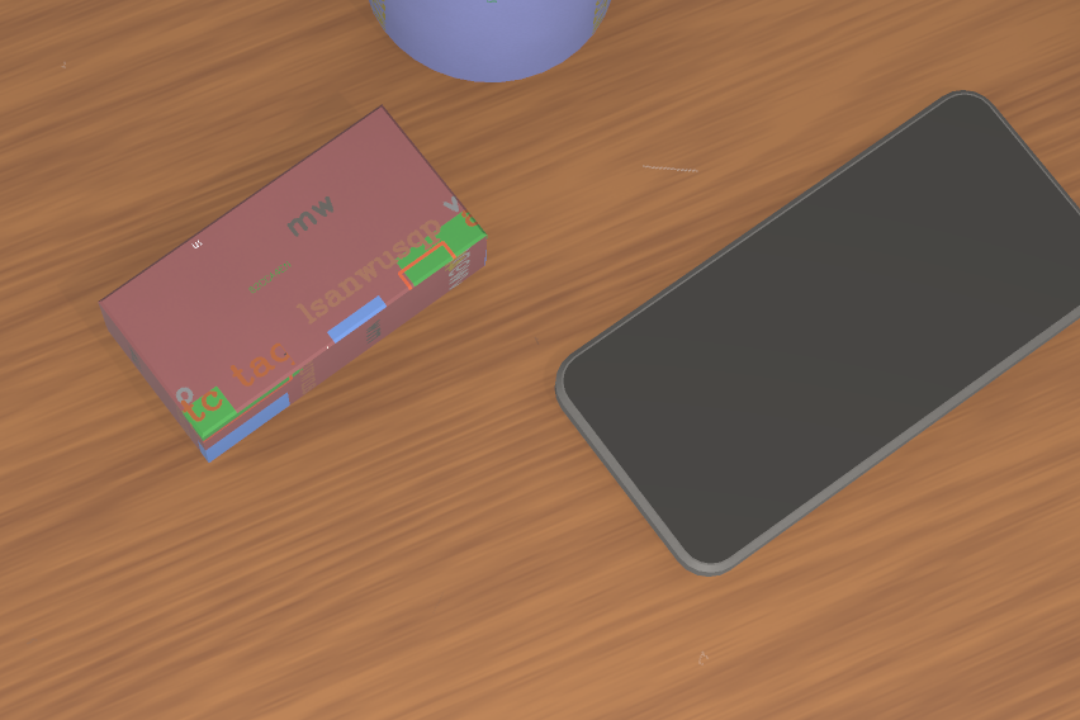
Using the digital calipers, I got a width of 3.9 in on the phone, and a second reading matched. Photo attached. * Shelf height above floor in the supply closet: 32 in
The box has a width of 2.8 in.
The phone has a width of 3.9 in.
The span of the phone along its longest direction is 8.1 in.
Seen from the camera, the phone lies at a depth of 42 in.
